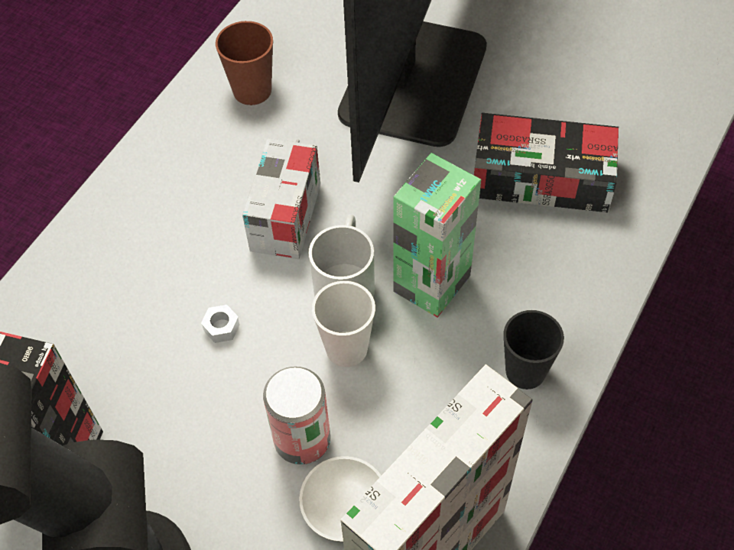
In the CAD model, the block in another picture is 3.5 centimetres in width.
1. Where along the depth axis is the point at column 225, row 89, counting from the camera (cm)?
151.6
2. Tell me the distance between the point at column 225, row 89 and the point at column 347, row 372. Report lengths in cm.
48.8
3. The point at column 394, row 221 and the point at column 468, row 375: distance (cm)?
21.2
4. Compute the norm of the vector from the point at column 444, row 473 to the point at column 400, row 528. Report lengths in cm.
6.1
